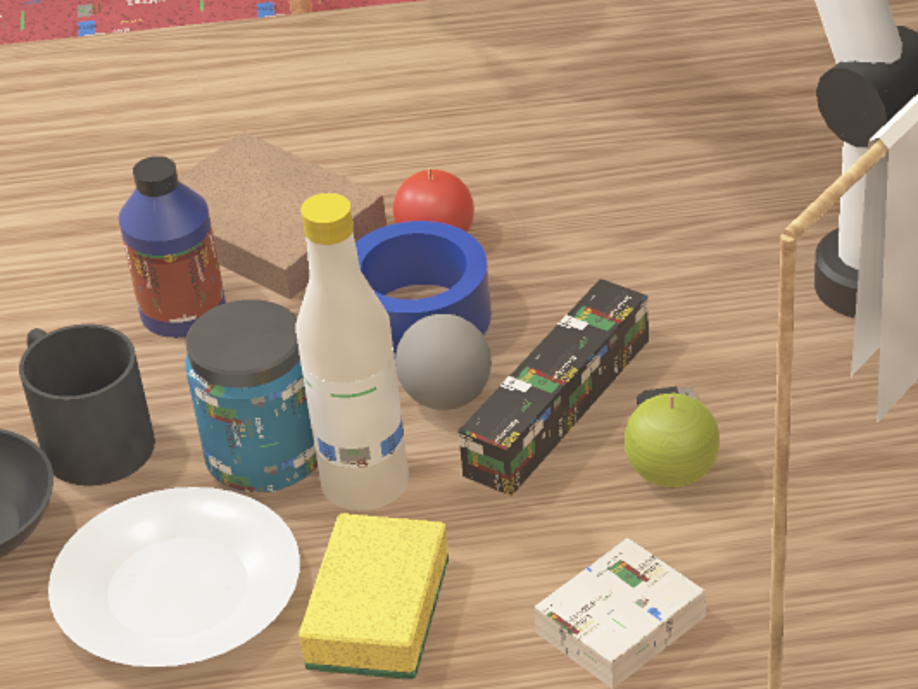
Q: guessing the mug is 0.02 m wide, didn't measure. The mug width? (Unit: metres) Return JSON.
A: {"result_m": 0.07}
